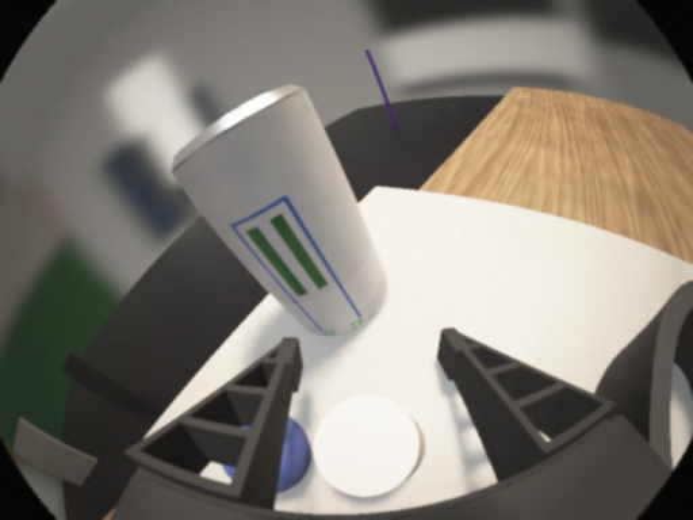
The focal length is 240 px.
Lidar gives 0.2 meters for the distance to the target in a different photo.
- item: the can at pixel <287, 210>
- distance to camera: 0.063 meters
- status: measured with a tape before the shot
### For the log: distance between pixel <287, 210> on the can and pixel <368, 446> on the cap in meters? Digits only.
0.068

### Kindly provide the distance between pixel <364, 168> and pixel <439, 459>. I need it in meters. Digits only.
1.818

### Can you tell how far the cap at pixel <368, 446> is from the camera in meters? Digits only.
0.051

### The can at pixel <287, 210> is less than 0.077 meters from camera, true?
yes

